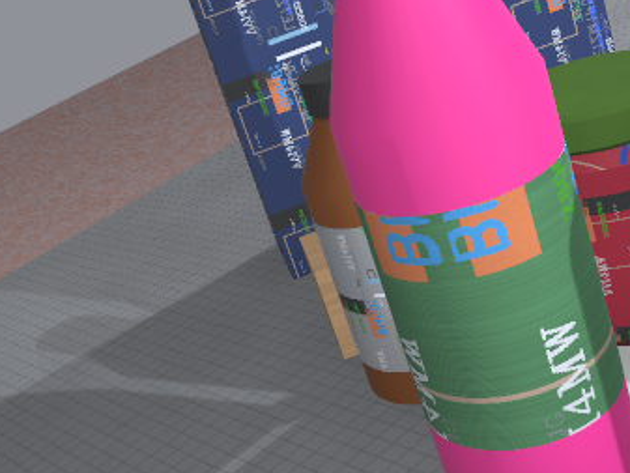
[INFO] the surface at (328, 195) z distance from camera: 38.6 cm.
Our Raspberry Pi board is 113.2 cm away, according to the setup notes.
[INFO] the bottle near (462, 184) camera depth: 27.3 cm.
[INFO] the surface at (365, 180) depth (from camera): 28.5 cm.
